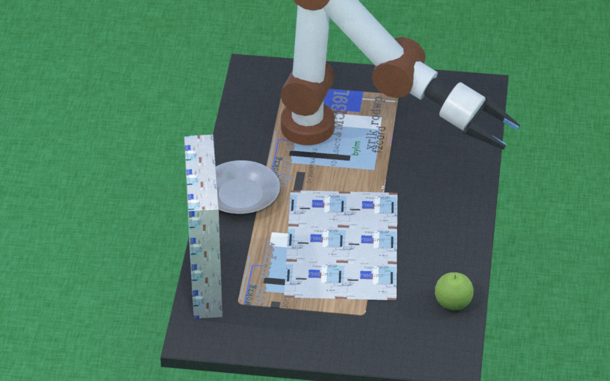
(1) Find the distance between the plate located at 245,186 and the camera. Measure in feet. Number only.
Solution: 14.9
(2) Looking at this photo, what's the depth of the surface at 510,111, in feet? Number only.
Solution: 20.2
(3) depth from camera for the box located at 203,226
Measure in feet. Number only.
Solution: 13.5
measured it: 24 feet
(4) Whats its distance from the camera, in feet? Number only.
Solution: 24
